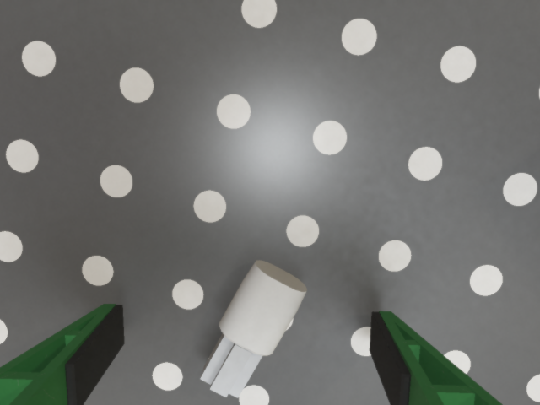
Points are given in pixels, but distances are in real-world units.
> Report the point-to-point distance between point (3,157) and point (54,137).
My estimate is 0.6 inches.
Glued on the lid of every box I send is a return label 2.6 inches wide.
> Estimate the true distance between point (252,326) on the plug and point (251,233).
I get 1 inch.
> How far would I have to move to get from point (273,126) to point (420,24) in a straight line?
Roughly 1.8 inches in a straight line.
